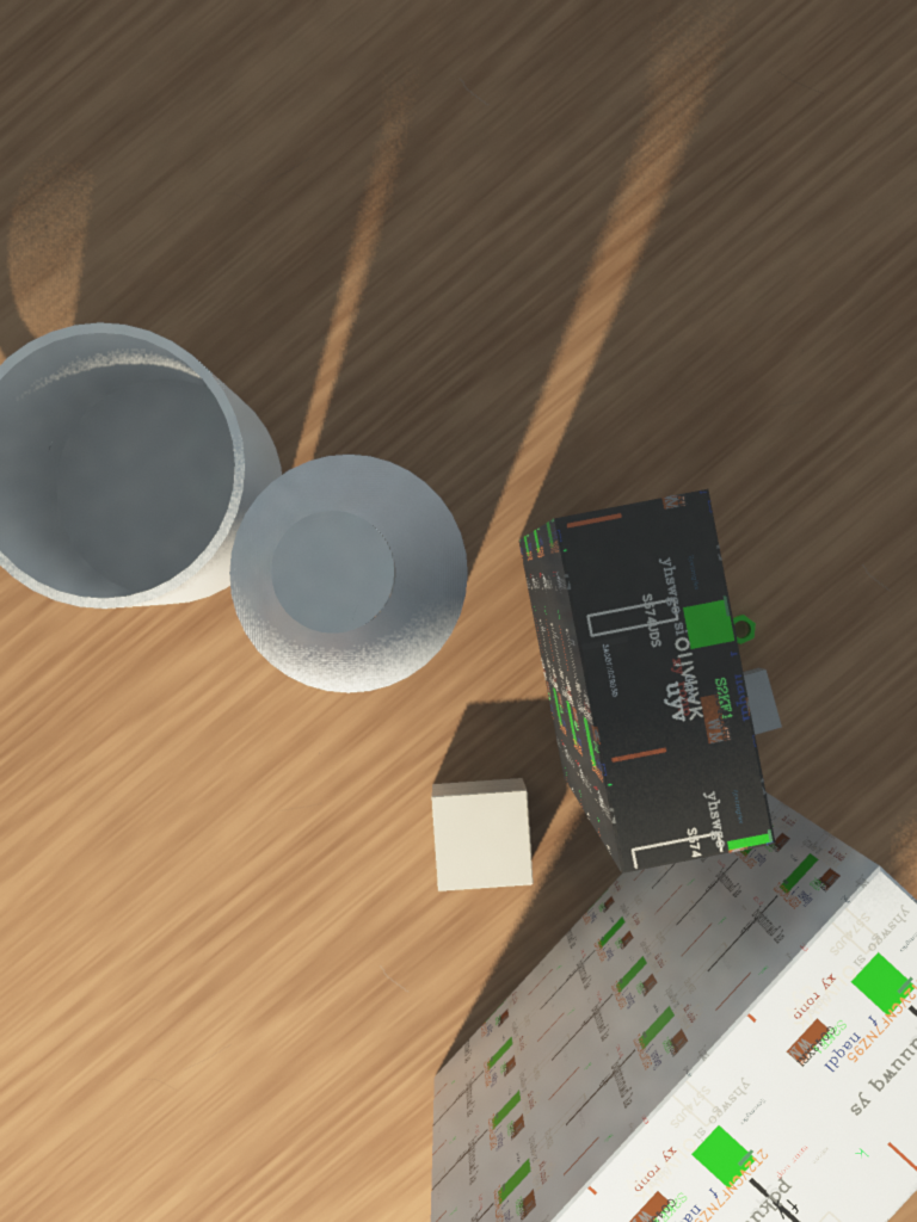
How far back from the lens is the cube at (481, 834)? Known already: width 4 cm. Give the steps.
True size = 4.0 cm (your figure)
Endpoints: (435, 837), (528, 831)
Size in the image = sqrt((528 - 435)^2 + (837 - 831)^2) = 93 px
Focal length ≈ 1540 px
Distance = focal length * true size / size in the image = 1540 * 4.0 / 93 = 66.2 cm
